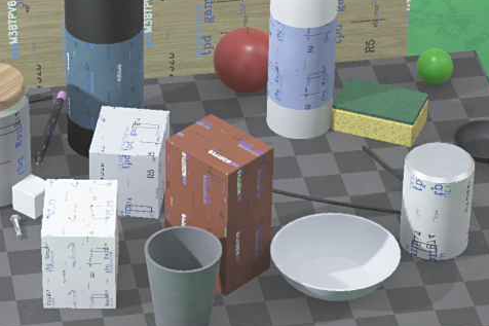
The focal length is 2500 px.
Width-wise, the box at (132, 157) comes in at 0.08 m.
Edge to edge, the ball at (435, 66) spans 0.04 m.
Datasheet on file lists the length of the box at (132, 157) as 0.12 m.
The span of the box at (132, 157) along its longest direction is 0.12 m.
